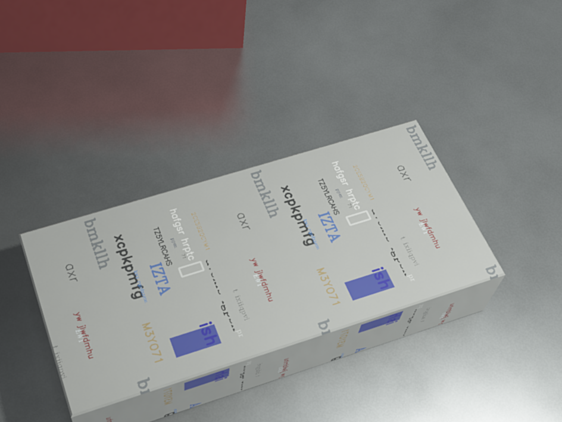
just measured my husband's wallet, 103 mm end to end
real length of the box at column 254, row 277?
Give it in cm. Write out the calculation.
Depth ≈ 40.3 cm
Edge pixels: (48, 339), (462, 201)
Size in pixels = sqrt((462 - 48)^2 + (339 - 201)^2) = 436 px
Focal length ≈ 950 px
Real size = depth * size in pixels / focal length = 40.3 * 436 / 950 = 18.5 cm
